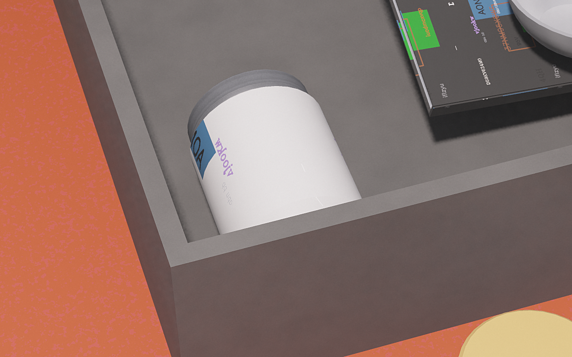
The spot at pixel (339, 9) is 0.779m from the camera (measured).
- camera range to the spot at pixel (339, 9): 0.779m
